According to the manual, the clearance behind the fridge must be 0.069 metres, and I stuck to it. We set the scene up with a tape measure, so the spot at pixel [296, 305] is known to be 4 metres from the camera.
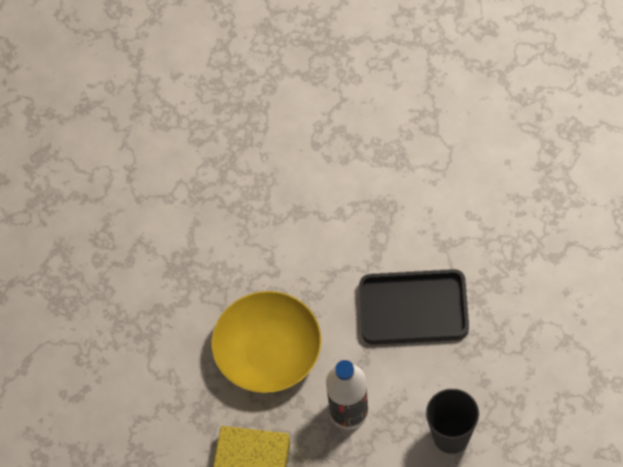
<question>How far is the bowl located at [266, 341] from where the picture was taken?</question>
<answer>4 metres.</answer>
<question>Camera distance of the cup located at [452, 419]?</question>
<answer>3.9 metres from the camera.</answer>
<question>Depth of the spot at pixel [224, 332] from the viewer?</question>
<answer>That's 4 metres.</answer>
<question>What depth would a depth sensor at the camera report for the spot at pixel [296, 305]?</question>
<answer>It's 4 metres away.</answer>
